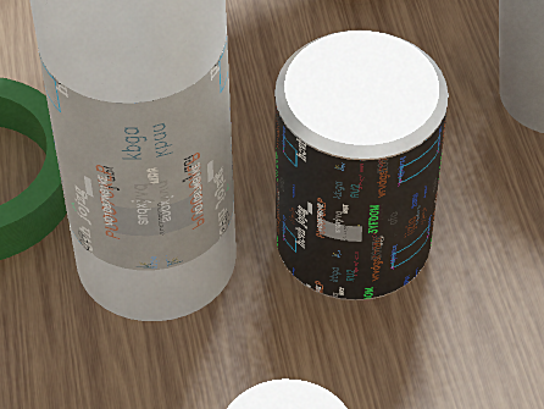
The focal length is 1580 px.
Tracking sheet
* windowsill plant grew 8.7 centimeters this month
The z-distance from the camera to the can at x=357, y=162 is 65.4 centimeters.
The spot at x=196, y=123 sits 63.8 centimeters from the camera.
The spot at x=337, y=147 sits 65.3 centimeters from the camera.
